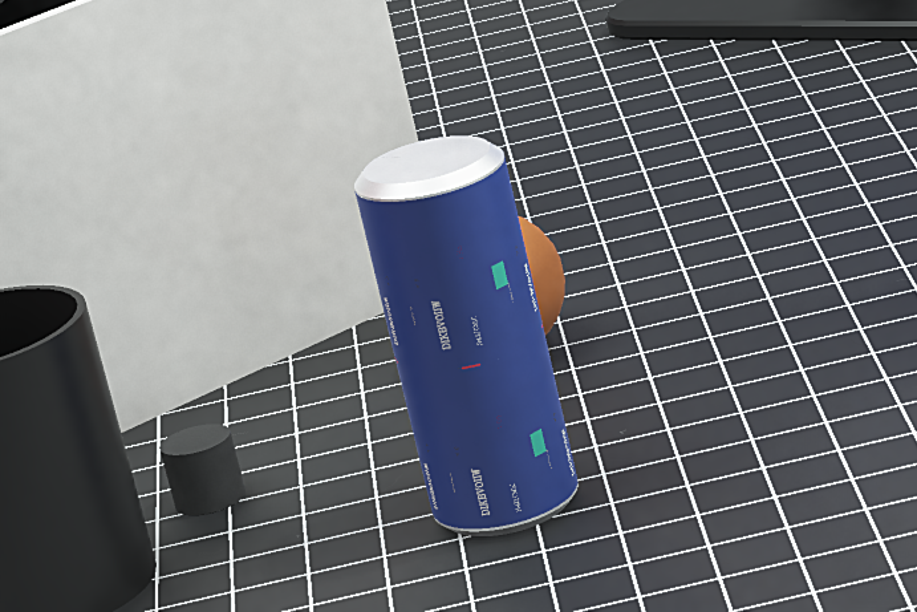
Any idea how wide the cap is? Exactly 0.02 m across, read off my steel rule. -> 0.02 m
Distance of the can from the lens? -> 0.97 m
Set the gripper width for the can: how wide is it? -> 0.04 m
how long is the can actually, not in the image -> 0.11 m
